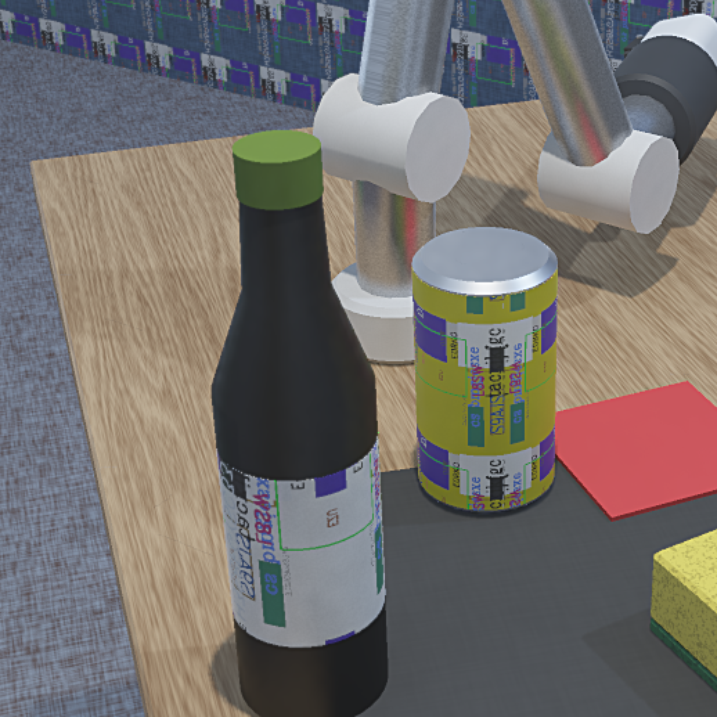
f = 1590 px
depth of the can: 70.5 cm
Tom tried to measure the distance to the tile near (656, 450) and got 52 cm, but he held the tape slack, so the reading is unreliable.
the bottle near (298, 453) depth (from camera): 56 cm
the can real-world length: 13.3 cm
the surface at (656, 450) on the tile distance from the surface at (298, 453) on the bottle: 27.5 cm
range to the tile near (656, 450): 79.1 cm
